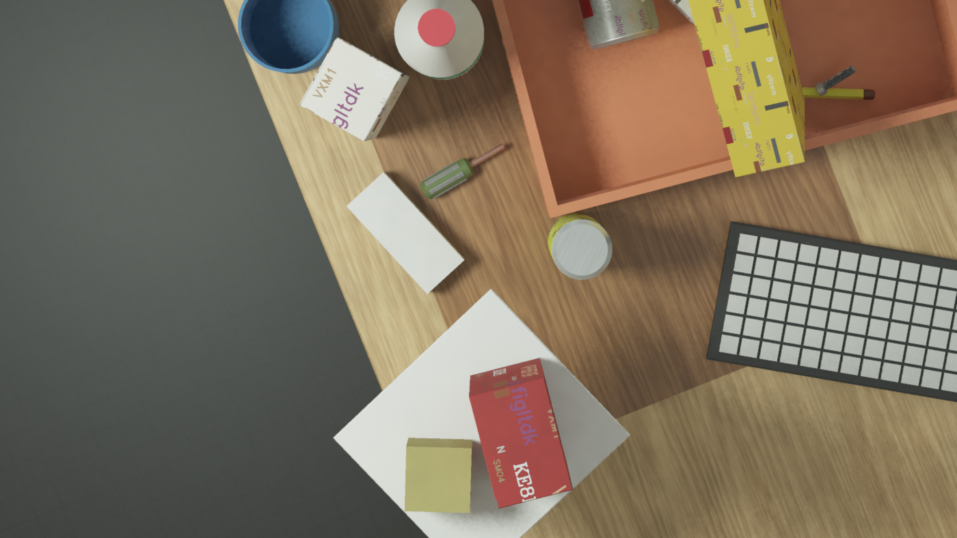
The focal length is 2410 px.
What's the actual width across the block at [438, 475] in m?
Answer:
The block at [438, 475]: about 0.05 m.
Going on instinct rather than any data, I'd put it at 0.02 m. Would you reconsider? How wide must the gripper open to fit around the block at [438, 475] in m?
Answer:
Around 0.05 m, I'd say.
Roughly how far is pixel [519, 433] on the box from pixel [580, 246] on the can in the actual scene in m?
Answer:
That's roughly 0.25 m.
